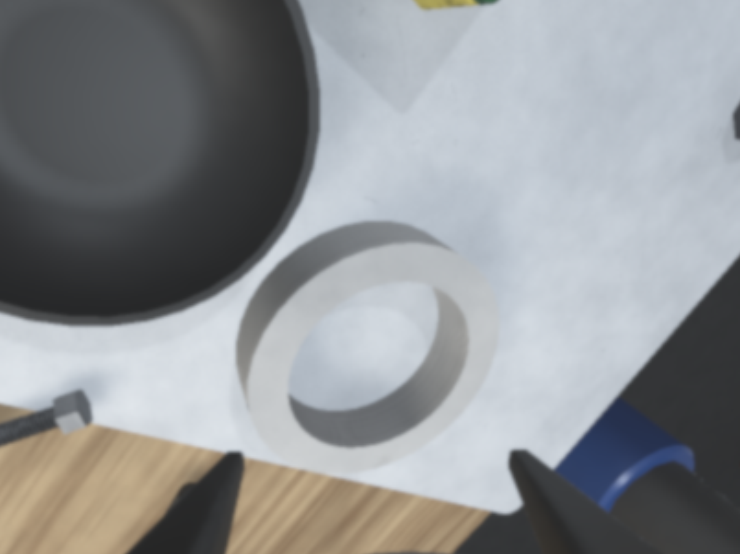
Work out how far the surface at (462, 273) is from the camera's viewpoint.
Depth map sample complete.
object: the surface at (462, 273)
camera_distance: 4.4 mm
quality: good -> 4.4 mm can't be right. It looks like about 178 mm.
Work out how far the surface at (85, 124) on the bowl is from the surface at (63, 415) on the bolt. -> ~93 mm.
